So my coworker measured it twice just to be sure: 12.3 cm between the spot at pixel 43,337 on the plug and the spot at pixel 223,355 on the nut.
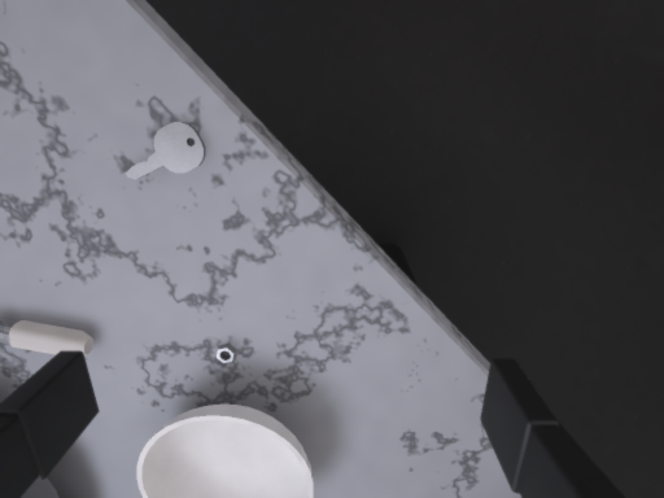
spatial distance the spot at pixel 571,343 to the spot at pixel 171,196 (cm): 140.1
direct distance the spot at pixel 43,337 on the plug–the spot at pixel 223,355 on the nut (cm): 12.3
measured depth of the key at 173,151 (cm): 22.8
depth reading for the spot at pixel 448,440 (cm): 29.9
